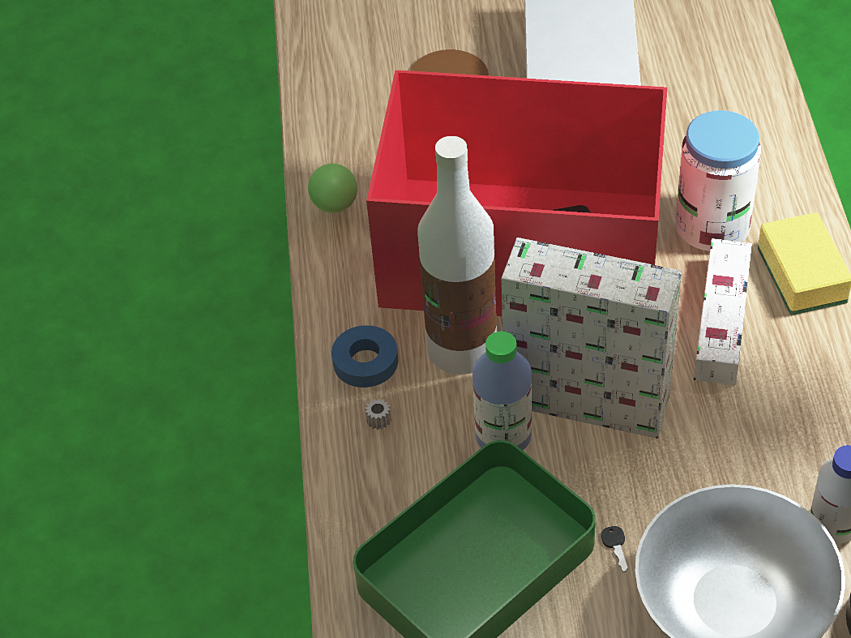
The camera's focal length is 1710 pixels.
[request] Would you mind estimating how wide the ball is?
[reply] 0.06m.
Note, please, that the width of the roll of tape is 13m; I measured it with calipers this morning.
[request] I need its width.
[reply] I think there's been a mix-up: it looks like 0.07m, not 13m.
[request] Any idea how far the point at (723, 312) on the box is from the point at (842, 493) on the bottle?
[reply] 0.28m.
